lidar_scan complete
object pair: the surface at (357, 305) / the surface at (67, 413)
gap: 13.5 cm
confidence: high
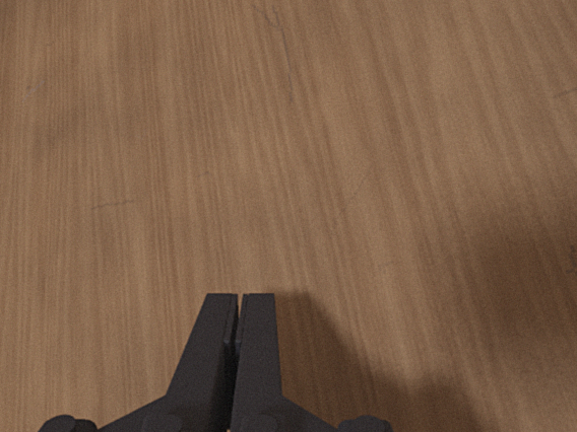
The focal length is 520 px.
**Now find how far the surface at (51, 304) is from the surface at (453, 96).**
About 19.4 cm.

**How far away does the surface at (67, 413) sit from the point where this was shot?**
About 21.6 cm.

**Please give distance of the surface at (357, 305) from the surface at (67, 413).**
13.5 cm.

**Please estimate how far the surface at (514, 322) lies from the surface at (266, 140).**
About 11 cm.

